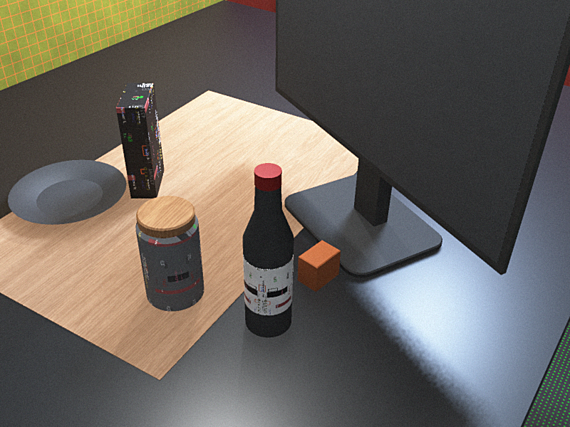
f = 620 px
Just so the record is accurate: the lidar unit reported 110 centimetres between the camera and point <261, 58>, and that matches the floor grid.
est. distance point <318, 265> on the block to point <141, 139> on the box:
25.5 centimetres.
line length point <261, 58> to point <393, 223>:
51.6 centimetres.
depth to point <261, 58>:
110 centimetres.
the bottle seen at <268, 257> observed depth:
51.8 centimetres.
